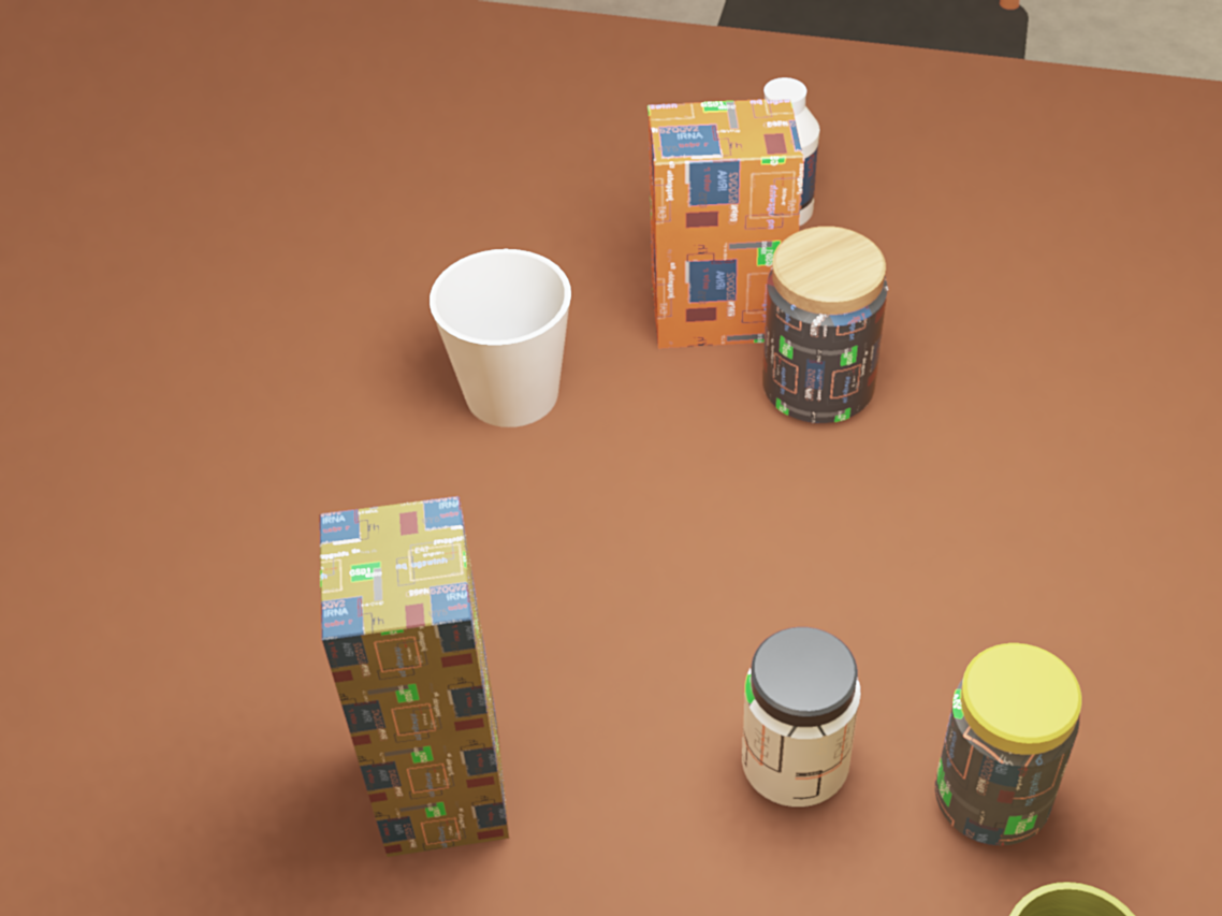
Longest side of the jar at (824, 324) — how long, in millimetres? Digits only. 130
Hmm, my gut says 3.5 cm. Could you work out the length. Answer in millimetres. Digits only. 130
